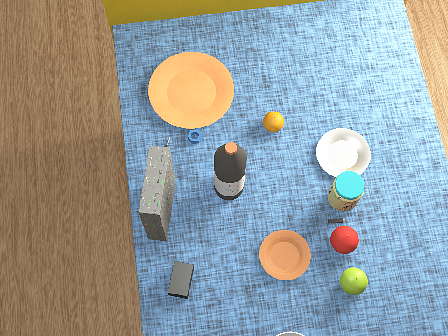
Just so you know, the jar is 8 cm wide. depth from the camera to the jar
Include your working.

Physical size = 8.0 cm (as stated)
Edges: (332, 184), (360, 198)
Apparent size = √((360 − 332)² + (198 − 184)²) = 31 px
Focal length ≈ 670 px
Depth = focal length × physical size / apparent size = 670 × 8.0 / 31 = 172.9 cm
